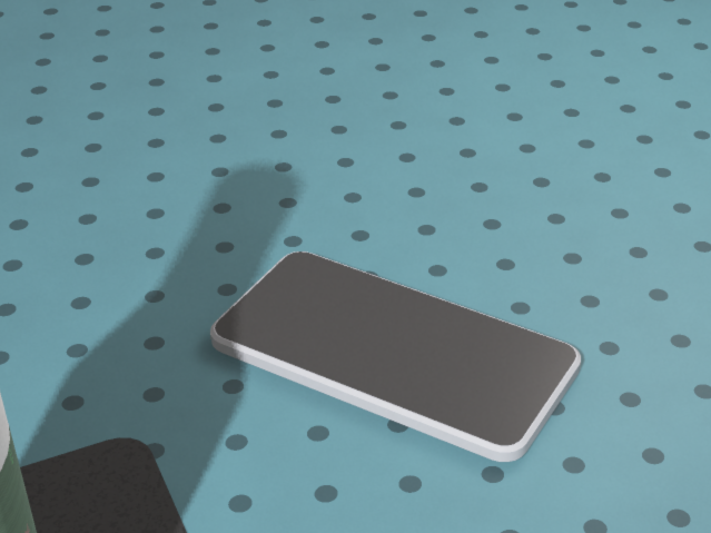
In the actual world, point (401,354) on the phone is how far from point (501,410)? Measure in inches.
2 inches
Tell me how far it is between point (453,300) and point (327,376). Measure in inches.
3 inches
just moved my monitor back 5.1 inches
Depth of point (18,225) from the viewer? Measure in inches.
24 inches
